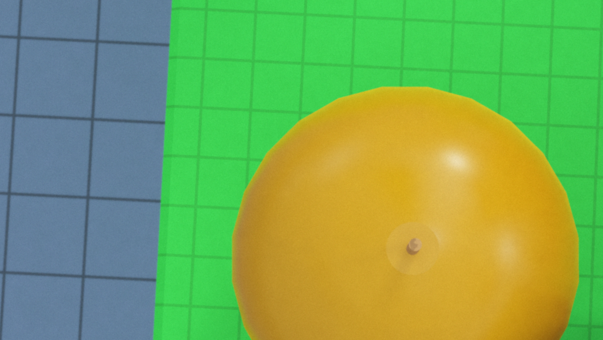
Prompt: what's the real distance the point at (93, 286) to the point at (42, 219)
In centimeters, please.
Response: 4.3 centimeters

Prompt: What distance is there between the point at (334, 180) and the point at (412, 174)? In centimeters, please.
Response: 1.6 centimeters

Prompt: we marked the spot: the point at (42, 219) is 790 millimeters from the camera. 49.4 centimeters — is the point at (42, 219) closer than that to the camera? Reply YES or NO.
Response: NO

